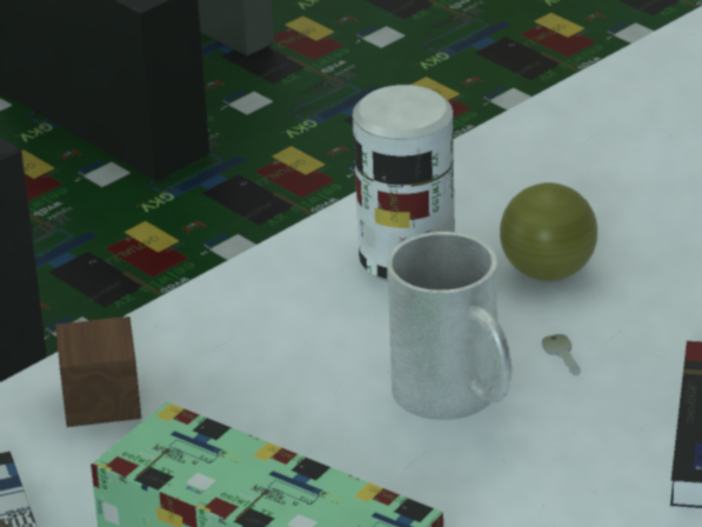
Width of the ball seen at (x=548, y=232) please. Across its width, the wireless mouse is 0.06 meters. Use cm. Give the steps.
Distance ≈ 187.9 cm
Endpoints: (500, 231), (597, 231)
Size in the image = 597 - 500 = 97 px
Focal length ≈ 2810 px
True size = distance * size in the image / focal length = 187.9 * 97 / 2810 = 6.5 cm
